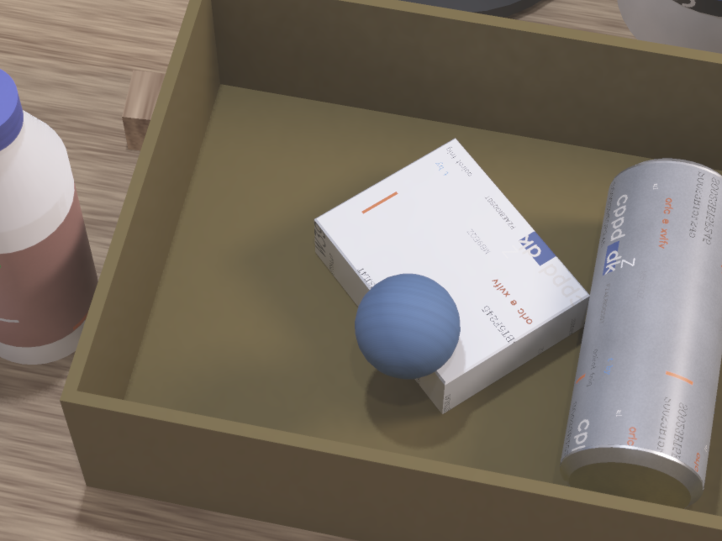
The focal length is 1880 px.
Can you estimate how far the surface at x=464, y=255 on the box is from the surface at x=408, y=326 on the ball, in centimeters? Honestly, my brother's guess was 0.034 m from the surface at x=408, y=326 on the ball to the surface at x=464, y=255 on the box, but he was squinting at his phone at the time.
6.8 centimeters.
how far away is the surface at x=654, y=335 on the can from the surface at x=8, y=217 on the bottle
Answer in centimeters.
23.9 centimeters.
